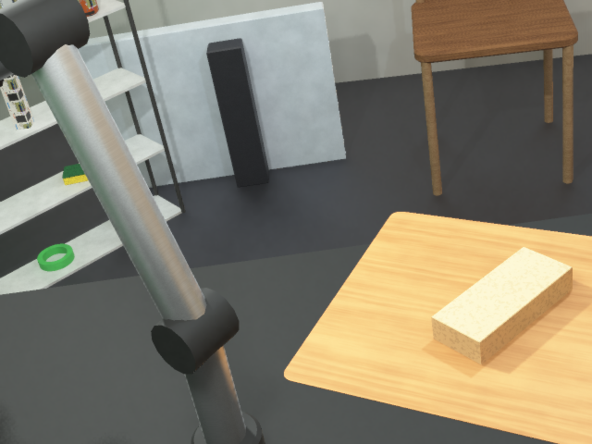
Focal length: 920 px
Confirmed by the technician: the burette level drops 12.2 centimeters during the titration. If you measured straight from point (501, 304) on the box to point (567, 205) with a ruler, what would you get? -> 169.2 centimeters.
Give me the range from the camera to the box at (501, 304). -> 99.5 centimeters.
